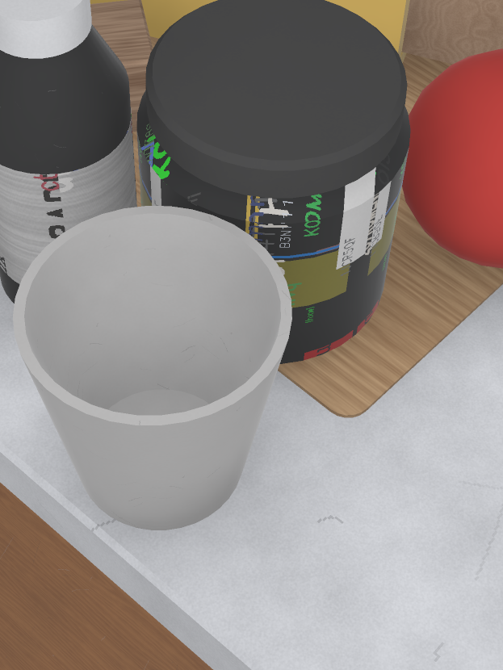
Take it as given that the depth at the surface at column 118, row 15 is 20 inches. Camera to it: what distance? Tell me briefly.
20 inches, as you mentioned.
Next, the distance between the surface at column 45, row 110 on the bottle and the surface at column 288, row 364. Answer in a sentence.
It comes to 5.1 inches.
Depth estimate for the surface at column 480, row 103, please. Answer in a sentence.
The camera is 17.1 inches from the surface at column 480, row 103.
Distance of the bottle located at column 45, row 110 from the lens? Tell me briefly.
15.1 inches from the camera.
